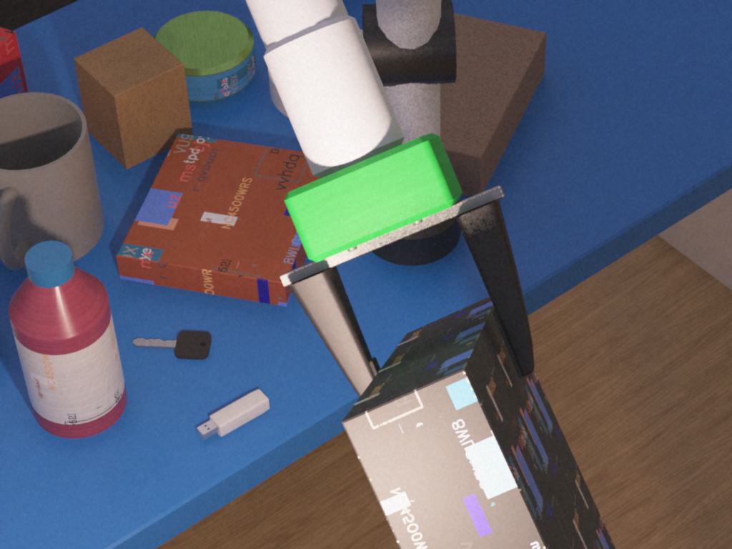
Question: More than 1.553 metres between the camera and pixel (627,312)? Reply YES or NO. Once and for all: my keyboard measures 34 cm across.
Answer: YES

